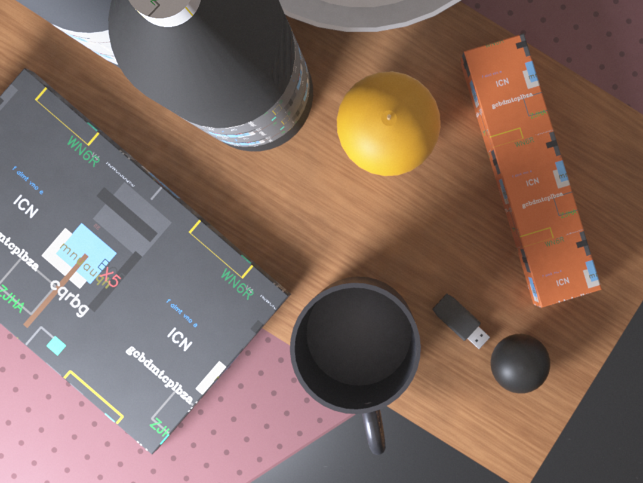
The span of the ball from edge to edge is 4 centimetres.
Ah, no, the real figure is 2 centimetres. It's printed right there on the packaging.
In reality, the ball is 2 centimetres wide.
